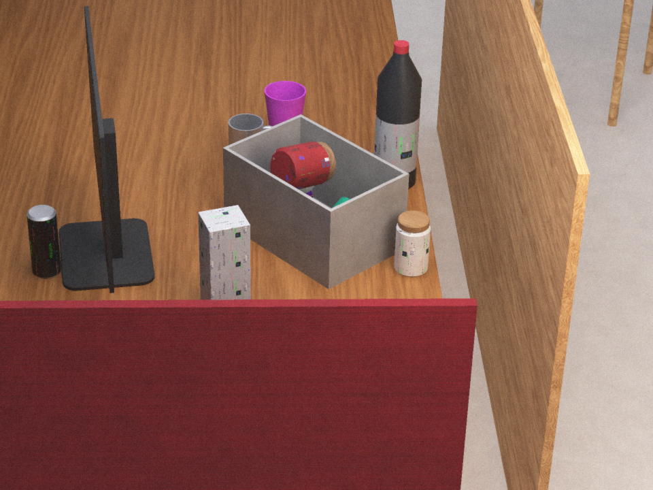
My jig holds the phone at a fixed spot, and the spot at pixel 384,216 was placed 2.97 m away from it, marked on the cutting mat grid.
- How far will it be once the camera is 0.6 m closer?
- 2.37 m
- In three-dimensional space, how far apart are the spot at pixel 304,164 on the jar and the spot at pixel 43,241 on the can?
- ~0.5 m
